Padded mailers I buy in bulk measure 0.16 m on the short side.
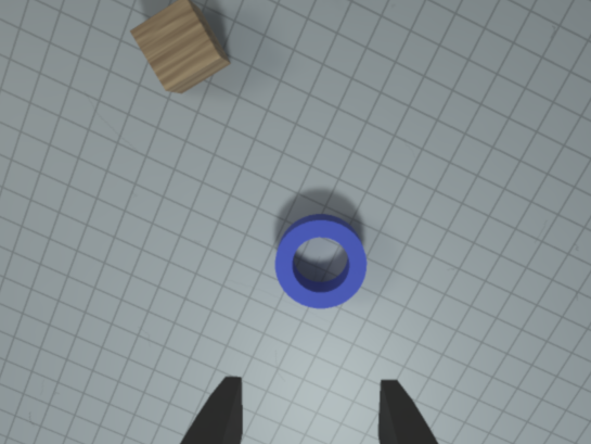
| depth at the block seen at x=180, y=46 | 0.247 m |
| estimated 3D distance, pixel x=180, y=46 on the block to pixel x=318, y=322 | 0.173 m |
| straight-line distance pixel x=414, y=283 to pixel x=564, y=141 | 0.115 m |
